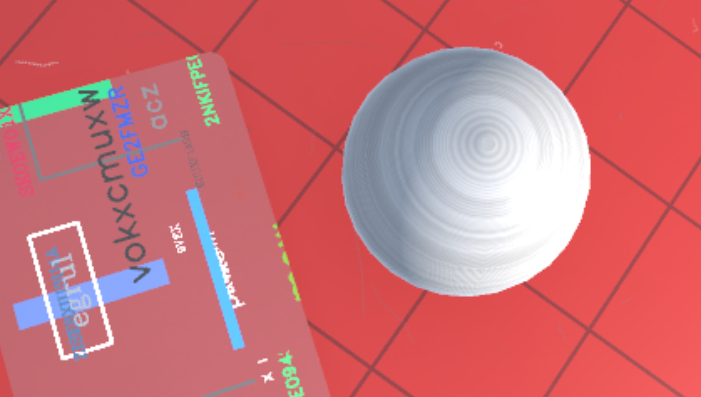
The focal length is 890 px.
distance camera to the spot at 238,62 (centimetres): 17.8
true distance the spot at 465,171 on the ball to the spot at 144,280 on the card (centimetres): 6.9
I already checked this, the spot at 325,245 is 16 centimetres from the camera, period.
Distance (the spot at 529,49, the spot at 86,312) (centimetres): 9.3
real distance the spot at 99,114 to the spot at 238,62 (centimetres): 2.6
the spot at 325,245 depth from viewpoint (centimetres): 16
